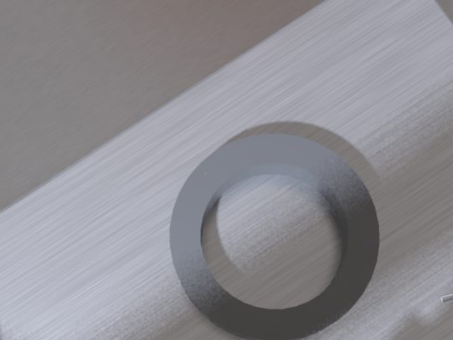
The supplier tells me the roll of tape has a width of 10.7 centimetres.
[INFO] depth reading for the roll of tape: 44.7 centimetres
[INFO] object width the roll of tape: 10.7 centimetres
